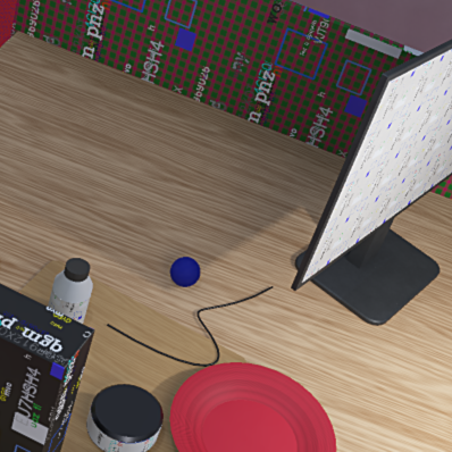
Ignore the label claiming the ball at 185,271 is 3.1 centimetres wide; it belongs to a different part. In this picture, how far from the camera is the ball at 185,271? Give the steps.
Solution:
Physical size: about 4.1 cm
Opposite edges: (170, 271), (200, 271)
Apparent size = 200 - 170 = 30 px
Focal length: about 1000 px
Depth = focal length * physical size / apparent size = 1000 * 4.1 / 30 = 136.7 cm
